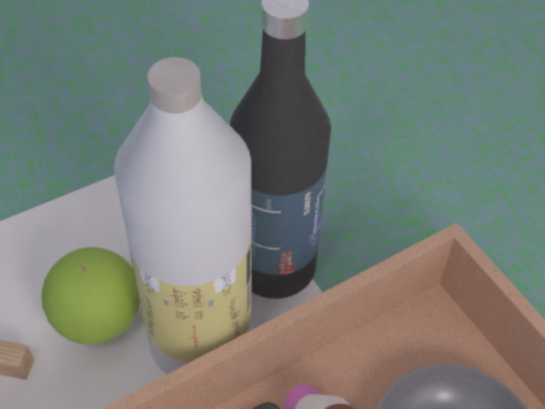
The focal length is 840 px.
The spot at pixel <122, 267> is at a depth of 69.6 centimetres.
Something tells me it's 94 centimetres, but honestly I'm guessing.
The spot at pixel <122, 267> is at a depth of 69.6 centimetres.
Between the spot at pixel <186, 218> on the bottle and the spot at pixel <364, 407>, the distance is 26.6 centimetres.
